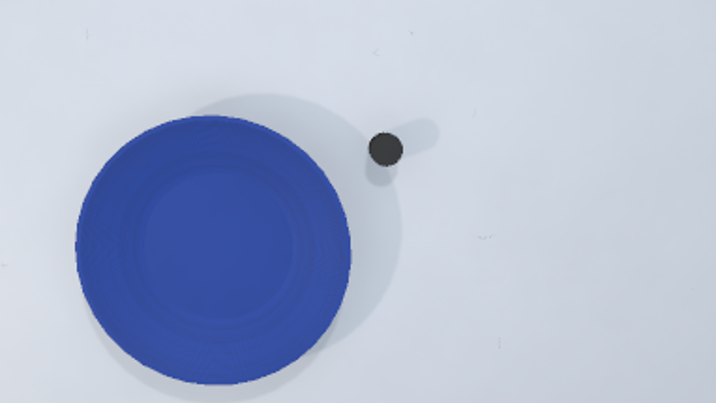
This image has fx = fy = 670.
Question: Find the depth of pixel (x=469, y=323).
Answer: 450 mm

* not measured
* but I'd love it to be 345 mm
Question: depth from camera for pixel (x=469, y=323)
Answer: 450 mm

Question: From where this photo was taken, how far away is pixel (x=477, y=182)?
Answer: 437 mm

